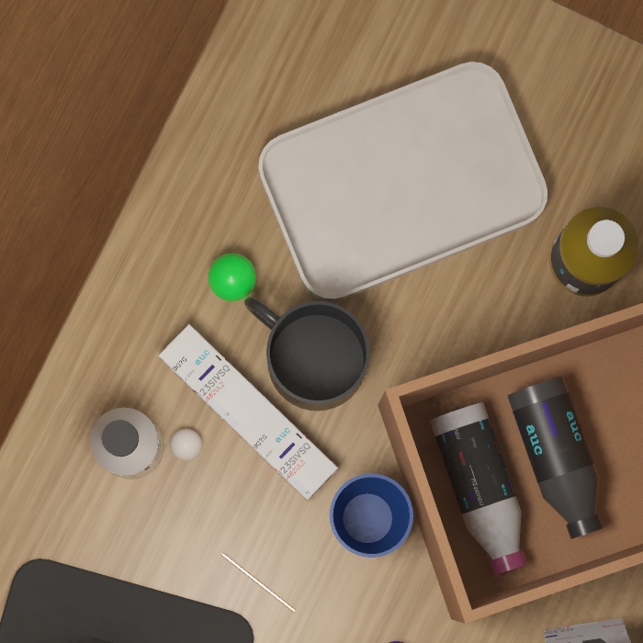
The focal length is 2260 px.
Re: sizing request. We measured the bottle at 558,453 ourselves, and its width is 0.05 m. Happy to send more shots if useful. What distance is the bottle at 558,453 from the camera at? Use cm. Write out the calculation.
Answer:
Actual size = 5.0 cm (as stated)
Endpoints: (533, 468), (589, 449)
Size in the image = √((589 - 533)² + (468 - 449)²) = 59 px
Depth = focal length × actual size / size in the image = 2260 × 5.0 / 59 = 191.5 cm
